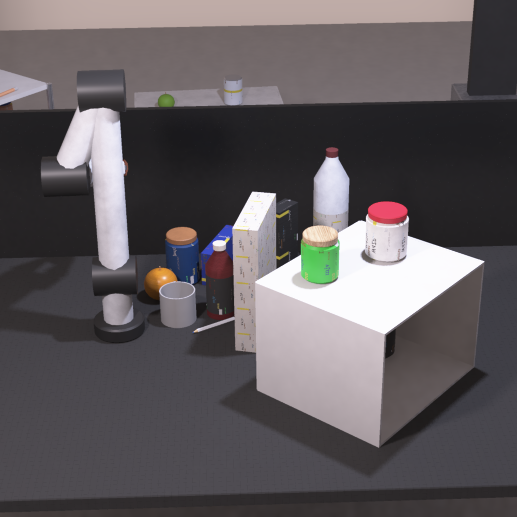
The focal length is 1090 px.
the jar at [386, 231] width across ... 0.09 metres.
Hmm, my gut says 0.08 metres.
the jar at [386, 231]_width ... 0.09 metres.
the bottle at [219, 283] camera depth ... 2.53 metres.
